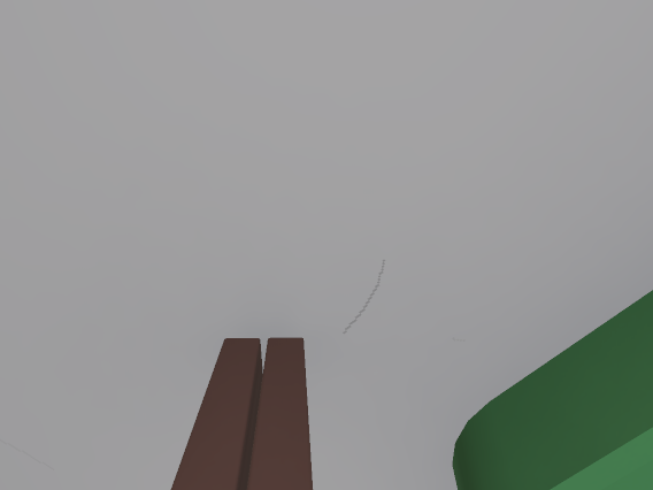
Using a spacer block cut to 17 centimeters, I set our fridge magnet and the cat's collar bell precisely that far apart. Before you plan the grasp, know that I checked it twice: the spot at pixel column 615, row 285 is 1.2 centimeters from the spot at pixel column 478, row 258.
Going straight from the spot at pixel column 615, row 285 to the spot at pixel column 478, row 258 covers 1.2 centimeters.
